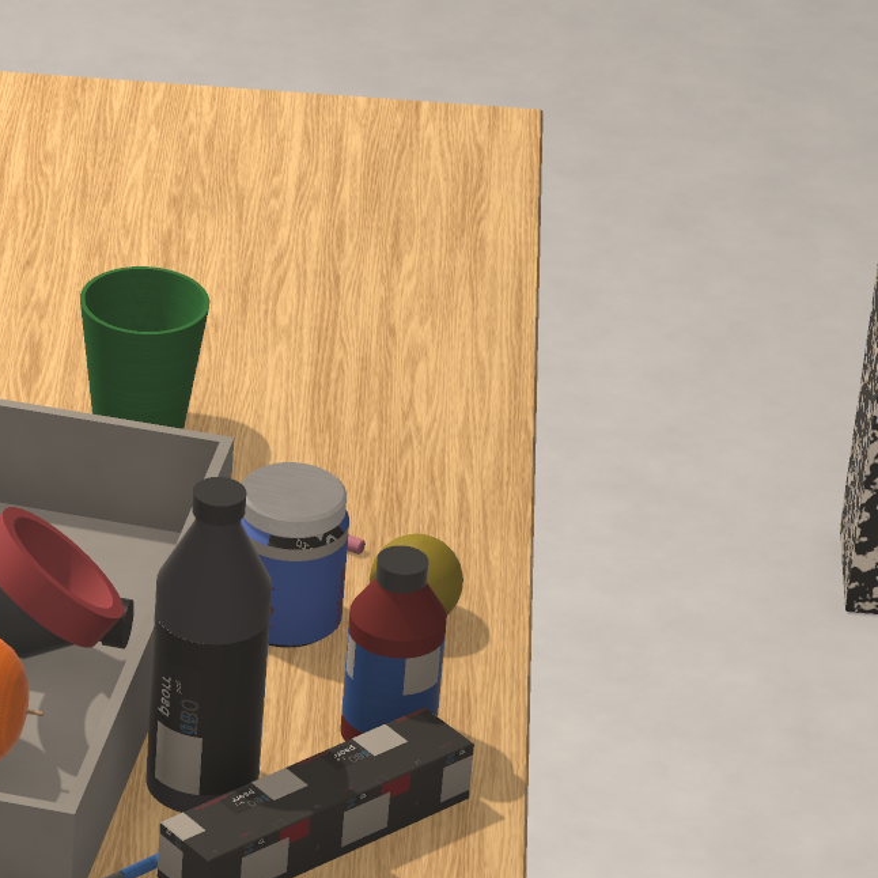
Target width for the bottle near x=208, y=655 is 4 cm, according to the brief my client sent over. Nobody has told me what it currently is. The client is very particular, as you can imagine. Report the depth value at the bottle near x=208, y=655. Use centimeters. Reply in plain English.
Approximately 287 cm.
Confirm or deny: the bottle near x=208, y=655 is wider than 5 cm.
Yes.
